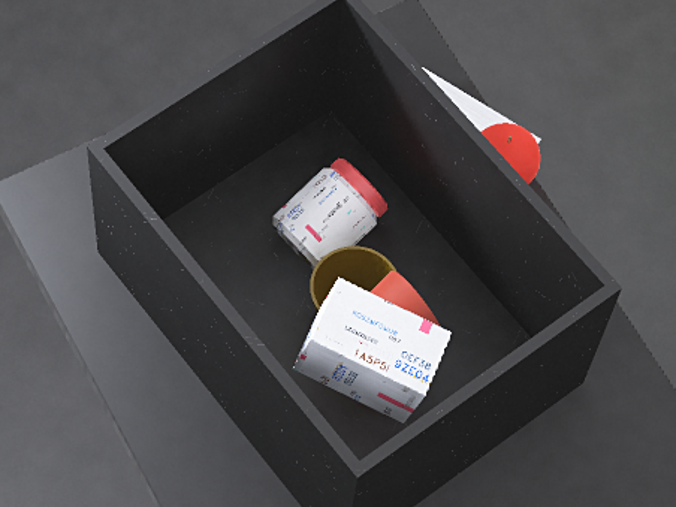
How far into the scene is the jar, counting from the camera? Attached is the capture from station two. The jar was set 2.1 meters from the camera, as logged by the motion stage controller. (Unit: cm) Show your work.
Depth ≈ 210.0 cm, as given
There's nothing to calculate: the depth is 210.0 cm.
